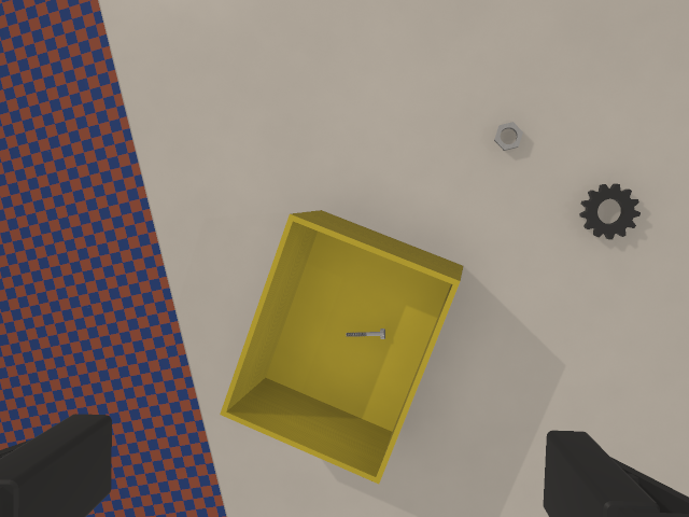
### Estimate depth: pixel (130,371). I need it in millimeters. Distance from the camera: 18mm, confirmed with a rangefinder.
It looks closer to 1195mm, so I'd double-check that 18mm.

